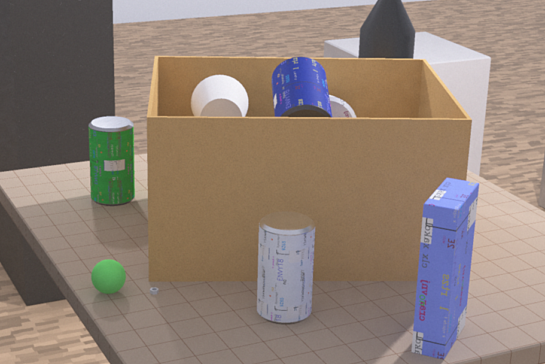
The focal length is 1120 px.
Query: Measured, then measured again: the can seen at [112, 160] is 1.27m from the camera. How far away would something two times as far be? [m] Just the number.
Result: 2.54
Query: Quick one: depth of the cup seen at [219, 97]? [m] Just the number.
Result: 1.17
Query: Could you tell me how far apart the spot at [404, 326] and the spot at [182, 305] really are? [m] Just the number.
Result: 0.21
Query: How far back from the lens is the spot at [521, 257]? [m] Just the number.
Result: 1.19
